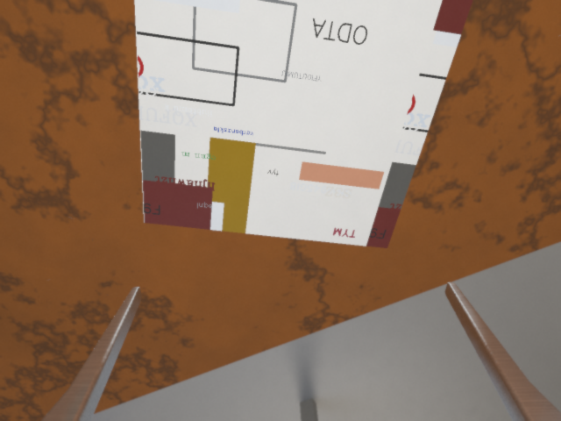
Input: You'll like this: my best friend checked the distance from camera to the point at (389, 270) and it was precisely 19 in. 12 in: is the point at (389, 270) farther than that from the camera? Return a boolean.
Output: True
